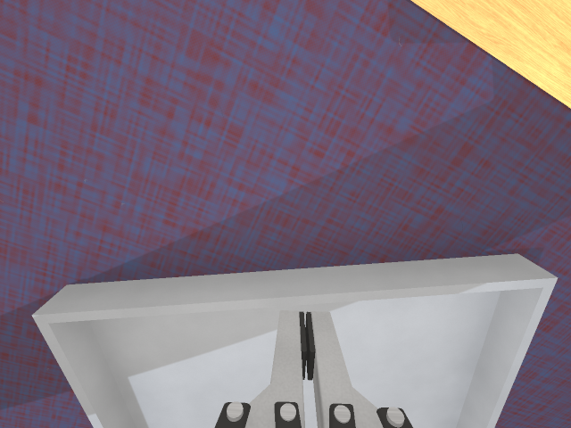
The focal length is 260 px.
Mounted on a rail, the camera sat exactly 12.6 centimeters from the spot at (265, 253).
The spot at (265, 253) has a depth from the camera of 12.6 centimeters.
